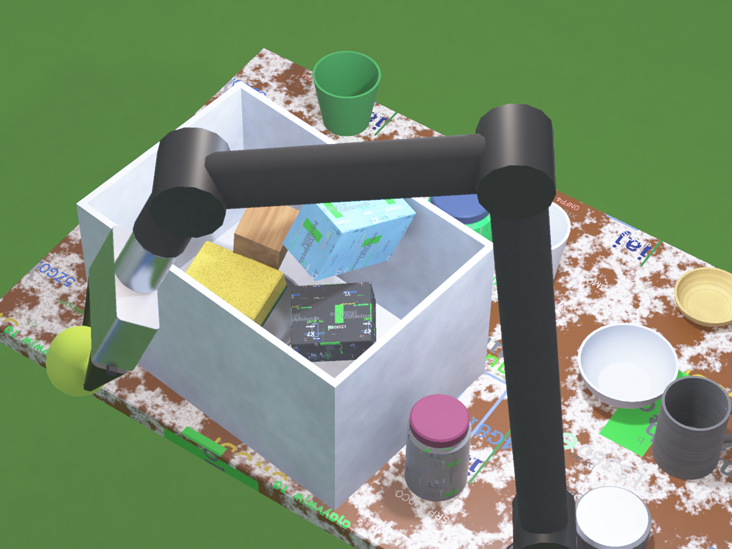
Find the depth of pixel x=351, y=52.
2.64 metres
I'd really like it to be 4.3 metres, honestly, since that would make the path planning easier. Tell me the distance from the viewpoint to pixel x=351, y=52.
2.64 metres
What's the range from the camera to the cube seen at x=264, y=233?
2.36 metres
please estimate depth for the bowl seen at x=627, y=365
2.41 metres
